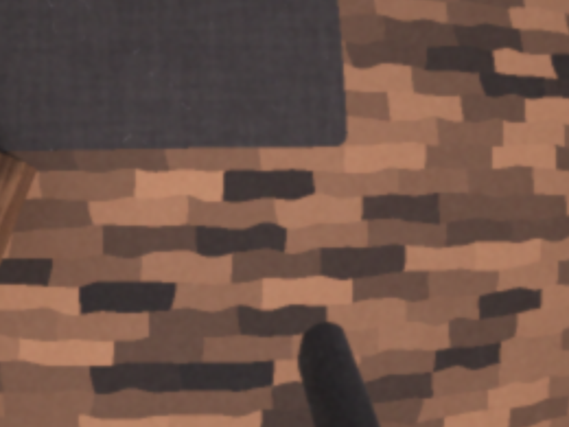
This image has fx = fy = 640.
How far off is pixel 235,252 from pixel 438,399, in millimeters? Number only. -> 166
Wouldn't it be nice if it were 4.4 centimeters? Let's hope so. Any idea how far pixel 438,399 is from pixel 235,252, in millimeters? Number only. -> 166
